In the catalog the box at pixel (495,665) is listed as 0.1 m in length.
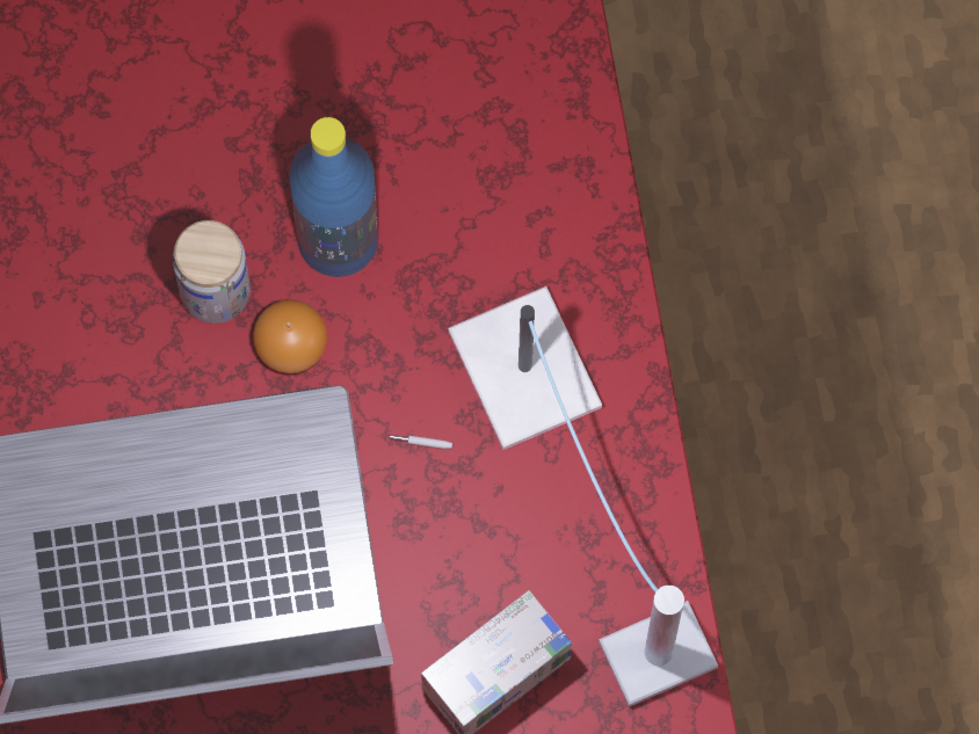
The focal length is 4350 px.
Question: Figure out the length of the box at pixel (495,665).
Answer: 0.1 m

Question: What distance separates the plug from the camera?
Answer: 3.07 m

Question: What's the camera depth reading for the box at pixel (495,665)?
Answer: 2.98 m

